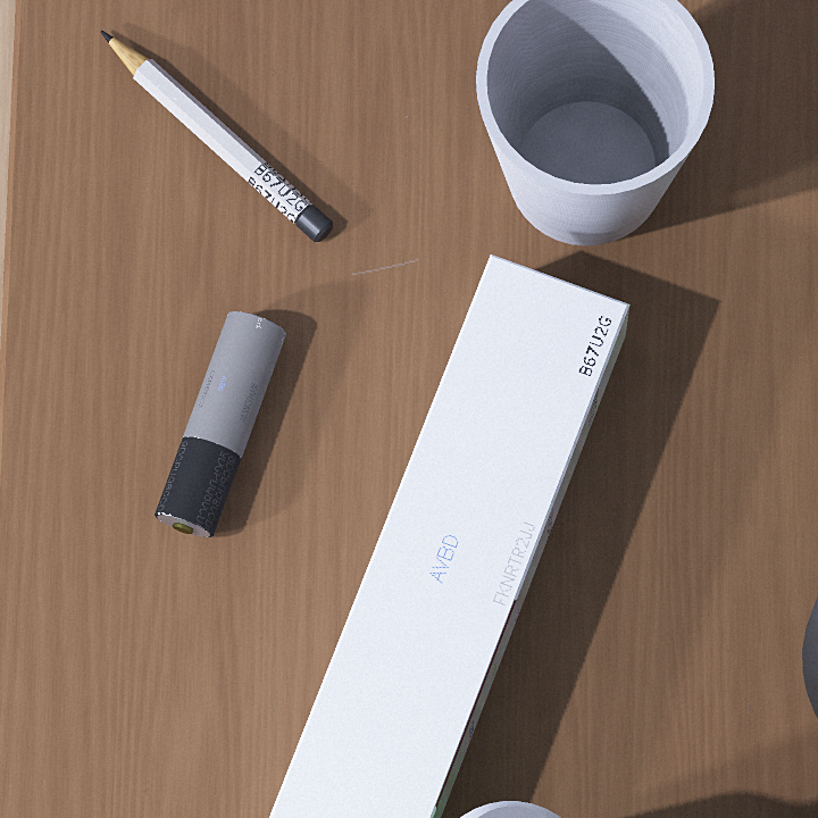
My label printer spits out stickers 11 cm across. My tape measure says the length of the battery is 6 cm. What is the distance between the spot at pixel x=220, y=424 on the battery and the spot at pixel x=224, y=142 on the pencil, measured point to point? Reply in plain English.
It comes to 8 cm.
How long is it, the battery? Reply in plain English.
Using the given value, 6 cm.
